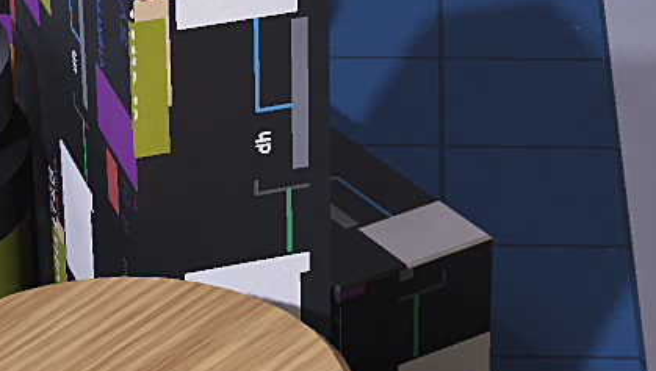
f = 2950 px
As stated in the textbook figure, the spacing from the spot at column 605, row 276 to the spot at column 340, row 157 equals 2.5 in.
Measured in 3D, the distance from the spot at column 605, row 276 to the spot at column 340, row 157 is 2.5 in.
